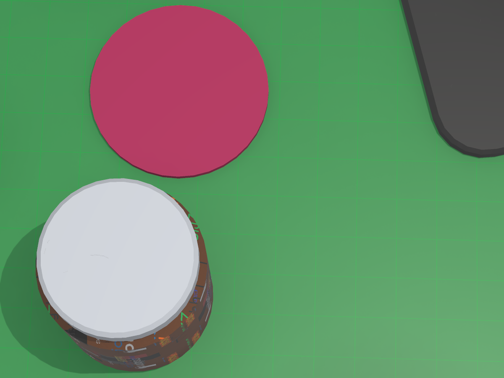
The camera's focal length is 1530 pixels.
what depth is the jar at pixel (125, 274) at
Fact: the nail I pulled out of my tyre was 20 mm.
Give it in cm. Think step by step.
True span ~ 7.4 cm
Edge pixels: (39, 292), (207, 258)
Span in the image = sqrt((207 - 39)**2 + (292 - 258)**2) = 171 px
Distance = focal length * true span / span in the image = 1530 * 7.4 / 171 = 66.2 cm
